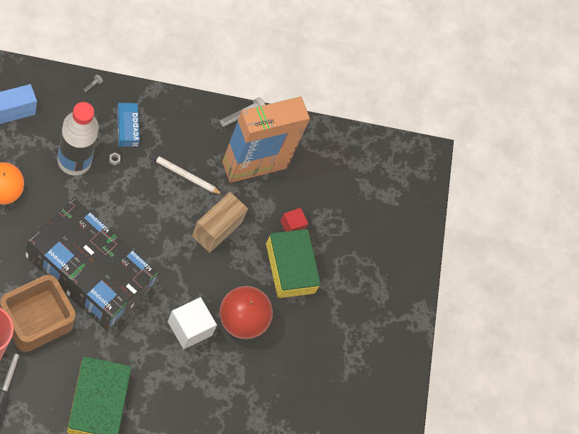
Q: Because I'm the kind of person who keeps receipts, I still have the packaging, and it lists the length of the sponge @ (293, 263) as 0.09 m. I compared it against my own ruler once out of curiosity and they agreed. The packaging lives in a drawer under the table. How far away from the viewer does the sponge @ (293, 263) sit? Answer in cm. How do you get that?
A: True size = 9.0 cm (from the question)
Edges: (286, 231), (300, 294)
Size in pixels = sqrt((300 - 286)^2 + (294 - 231)^2) = 65 px
Focal length: about 1680 px
Depth = focal length * true size / size in pixels = 1680 * 9.0 / 65 = 232.6 cm
